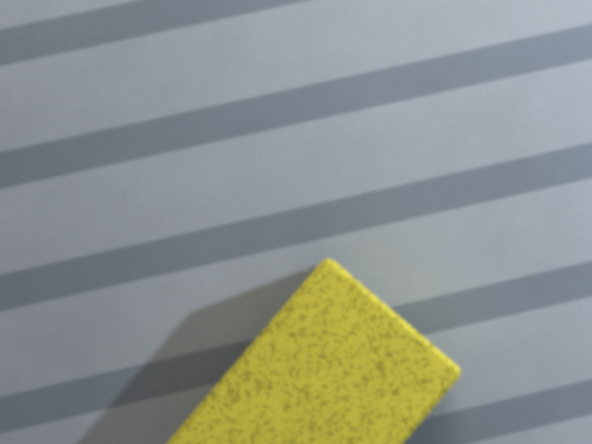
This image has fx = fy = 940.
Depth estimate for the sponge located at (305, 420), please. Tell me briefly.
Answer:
The depth is 36.4 cm.
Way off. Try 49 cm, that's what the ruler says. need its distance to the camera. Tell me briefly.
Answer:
Using the given value, 49 cm.
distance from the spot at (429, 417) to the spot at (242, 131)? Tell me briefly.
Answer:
Straight line: 19.9 cm.
